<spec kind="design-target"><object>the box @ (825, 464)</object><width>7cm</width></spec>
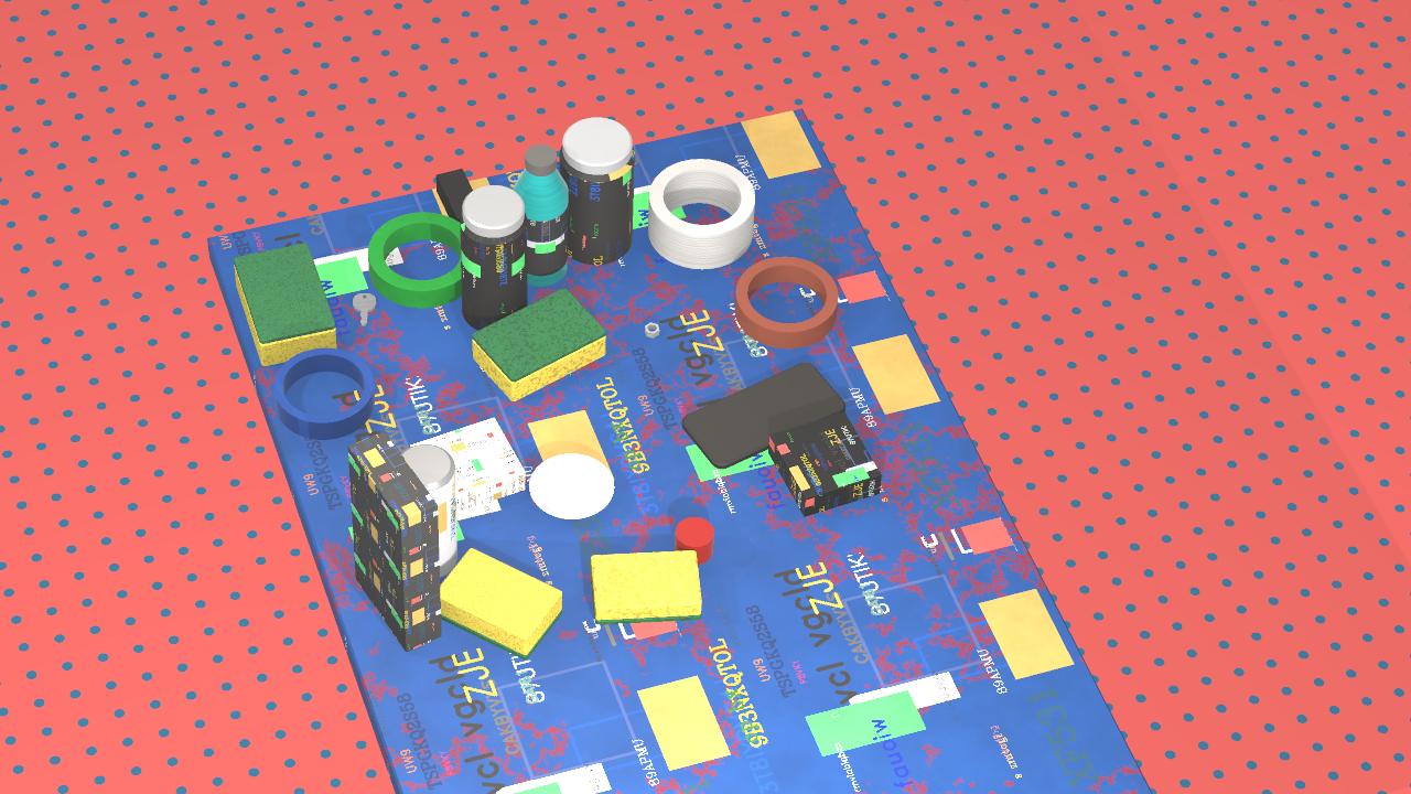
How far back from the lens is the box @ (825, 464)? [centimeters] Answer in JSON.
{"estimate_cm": 327}
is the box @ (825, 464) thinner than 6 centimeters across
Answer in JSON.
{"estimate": false}
